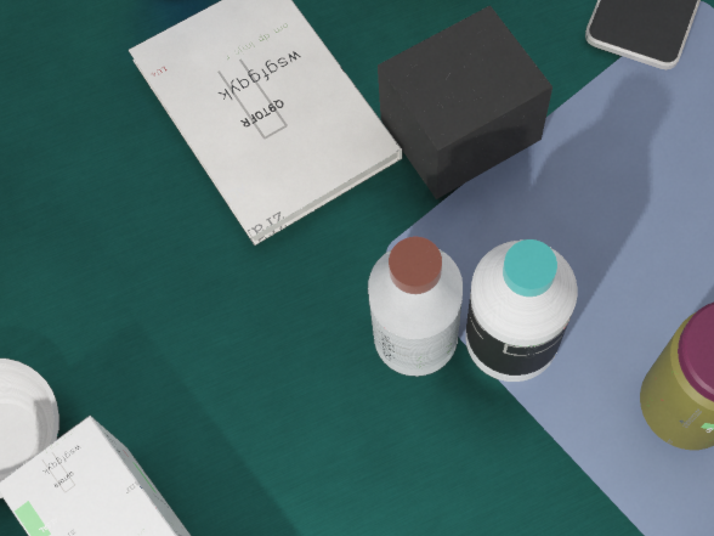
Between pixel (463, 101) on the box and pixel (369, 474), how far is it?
From pixel (463, 101) on the box to pixel (369, 474) it is 249 millimetres.
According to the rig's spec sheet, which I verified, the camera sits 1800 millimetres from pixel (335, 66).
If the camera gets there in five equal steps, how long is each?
Going by the figure you gave, it's 360 millimetres.
